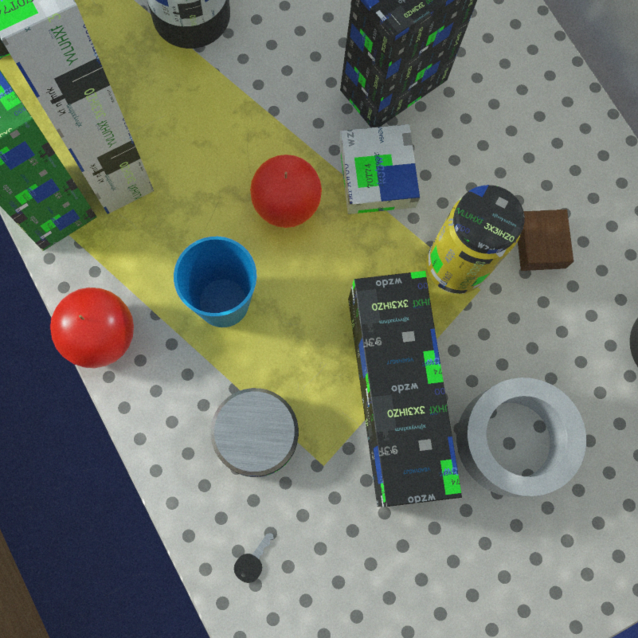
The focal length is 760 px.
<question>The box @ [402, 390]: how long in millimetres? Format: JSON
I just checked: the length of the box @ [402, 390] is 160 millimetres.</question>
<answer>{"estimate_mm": 160}</answer>
